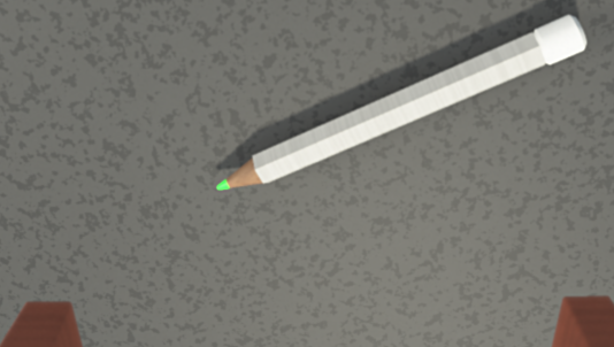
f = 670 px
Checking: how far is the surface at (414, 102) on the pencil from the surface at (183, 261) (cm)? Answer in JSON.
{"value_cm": 8.7}

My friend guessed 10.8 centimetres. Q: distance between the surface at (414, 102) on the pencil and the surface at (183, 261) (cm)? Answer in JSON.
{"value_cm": 8.7}

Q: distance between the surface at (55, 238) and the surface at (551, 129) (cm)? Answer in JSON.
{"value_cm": 14.6}

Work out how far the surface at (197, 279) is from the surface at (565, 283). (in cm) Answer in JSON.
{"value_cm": 11.2}

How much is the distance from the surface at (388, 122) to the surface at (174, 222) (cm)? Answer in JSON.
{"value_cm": 7.2}

